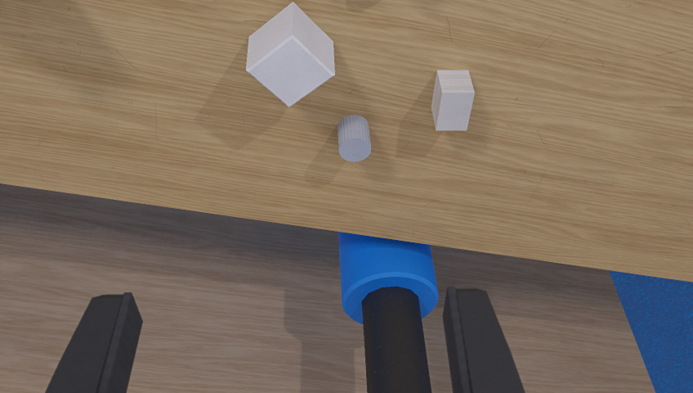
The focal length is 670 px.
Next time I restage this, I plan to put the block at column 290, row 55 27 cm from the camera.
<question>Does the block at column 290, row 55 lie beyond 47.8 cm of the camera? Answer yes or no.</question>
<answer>no</answer>
